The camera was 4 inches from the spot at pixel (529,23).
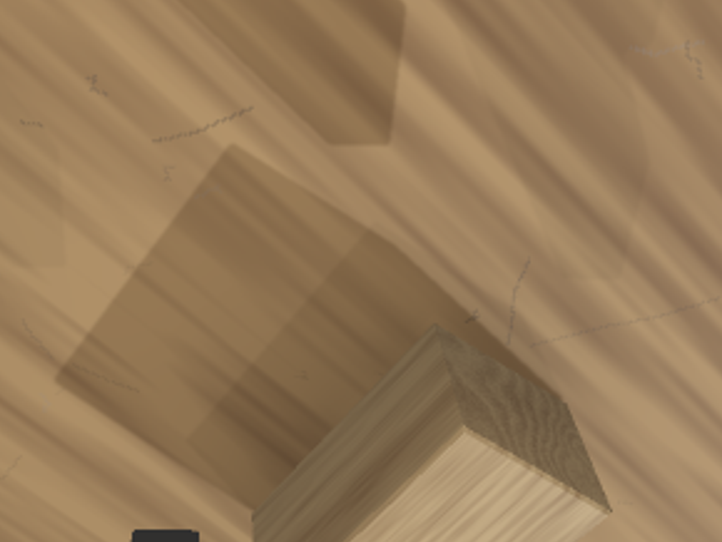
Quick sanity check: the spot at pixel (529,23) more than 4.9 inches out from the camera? no
